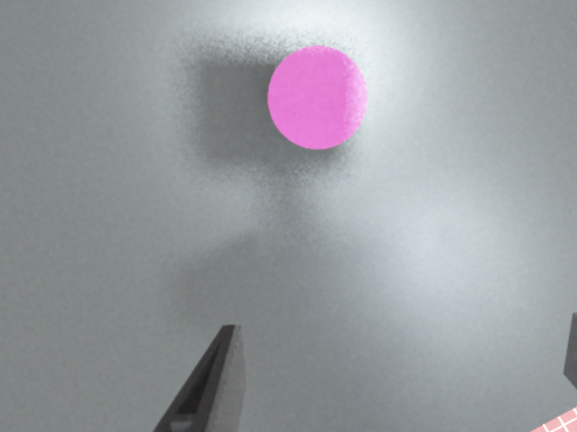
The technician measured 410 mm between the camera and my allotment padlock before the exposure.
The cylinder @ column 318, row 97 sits 161 mm from the camera.
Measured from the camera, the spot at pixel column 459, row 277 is 214 mm away.
